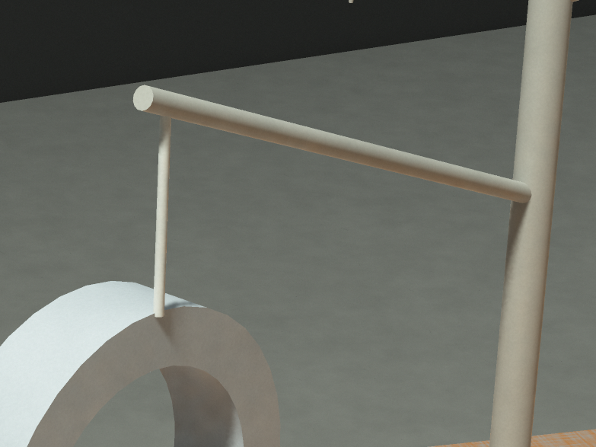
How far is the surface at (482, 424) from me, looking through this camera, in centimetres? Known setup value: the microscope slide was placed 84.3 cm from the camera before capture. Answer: Roughly 277.8 cm.
